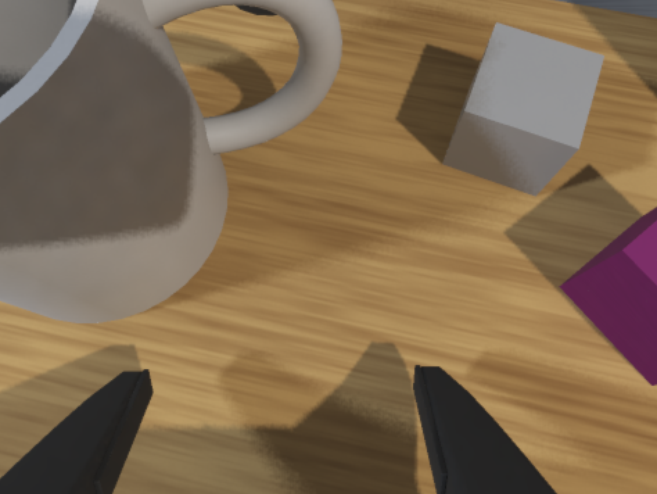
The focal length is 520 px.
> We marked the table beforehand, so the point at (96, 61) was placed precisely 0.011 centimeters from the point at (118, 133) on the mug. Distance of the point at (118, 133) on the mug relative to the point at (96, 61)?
0.011 centimeters can't be right. It looks like about 1.4 centimeters.
